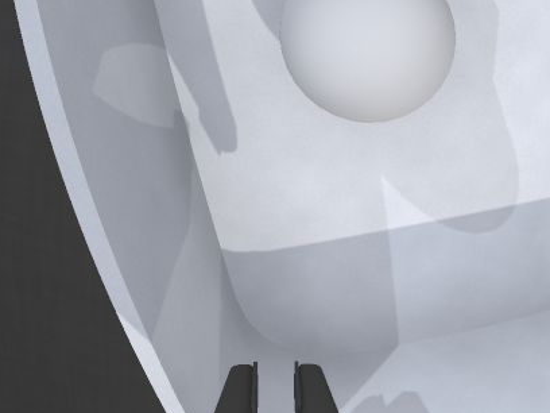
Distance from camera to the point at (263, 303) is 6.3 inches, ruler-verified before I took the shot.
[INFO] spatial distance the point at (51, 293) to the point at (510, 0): 8.5 inches.
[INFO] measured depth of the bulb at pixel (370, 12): 3.2 inches.
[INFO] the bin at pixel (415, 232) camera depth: 5.7 inches.
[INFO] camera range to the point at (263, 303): 6.3 inches.
